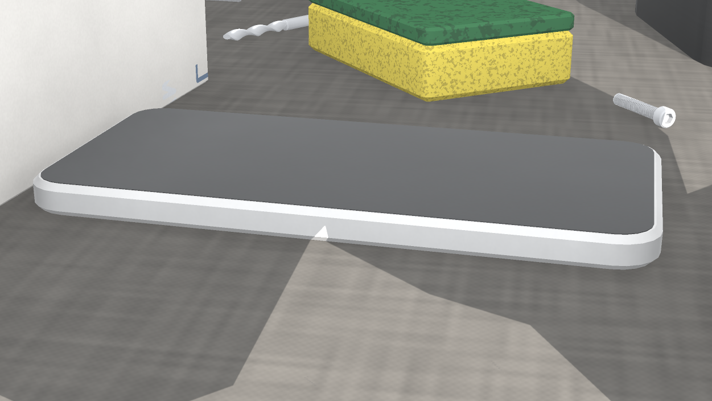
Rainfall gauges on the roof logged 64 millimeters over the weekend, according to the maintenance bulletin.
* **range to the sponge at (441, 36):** 367 millimeters.
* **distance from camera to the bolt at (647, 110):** 352 millimeters.
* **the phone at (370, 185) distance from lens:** 271 millimeters.
